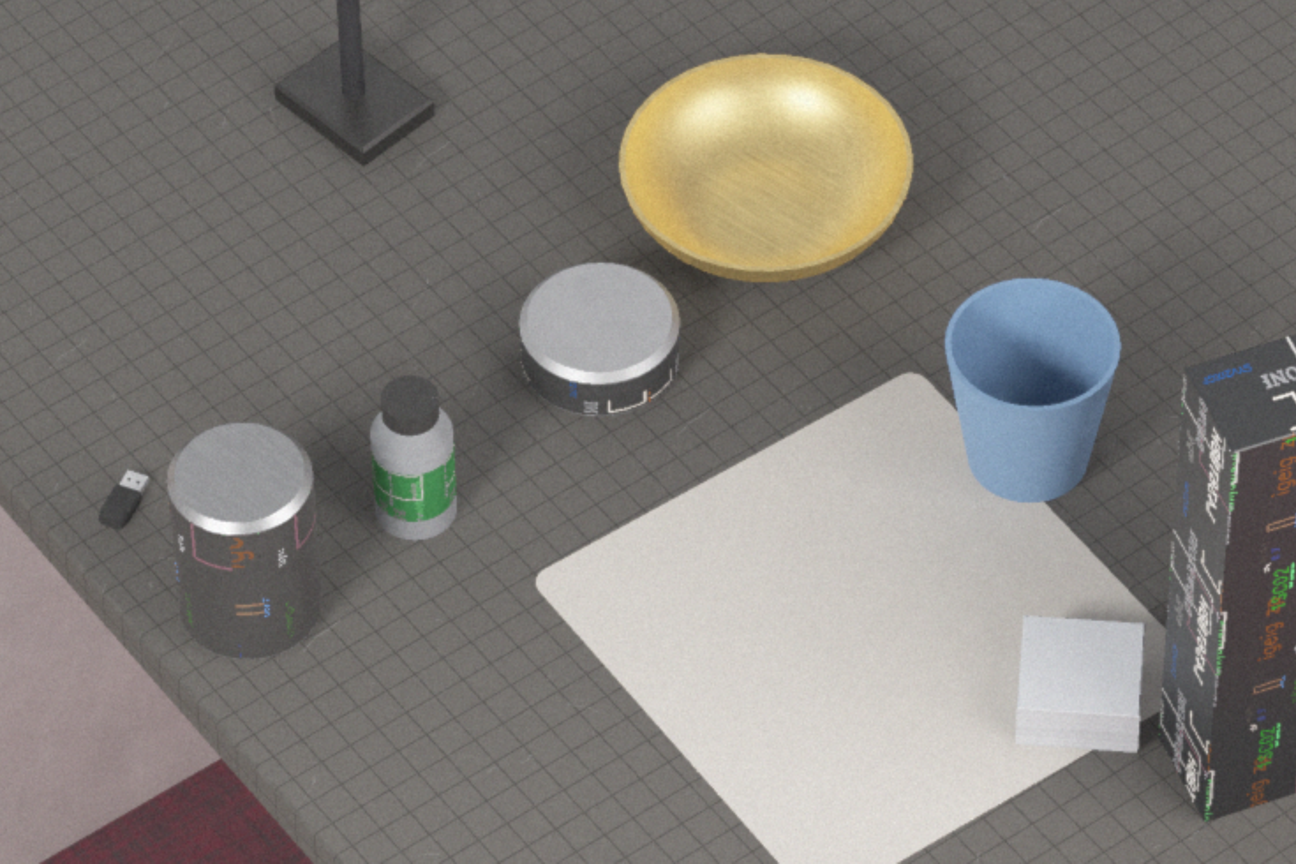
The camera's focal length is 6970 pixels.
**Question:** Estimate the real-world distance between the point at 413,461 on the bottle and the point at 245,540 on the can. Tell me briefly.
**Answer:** Estimated: 0.4 ft.

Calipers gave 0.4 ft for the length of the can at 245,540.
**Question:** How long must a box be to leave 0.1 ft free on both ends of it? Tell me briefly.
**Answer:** That would be 0.6 ft.

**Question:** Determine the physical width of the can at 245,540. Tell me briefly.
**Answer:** 0.2 ft wide.

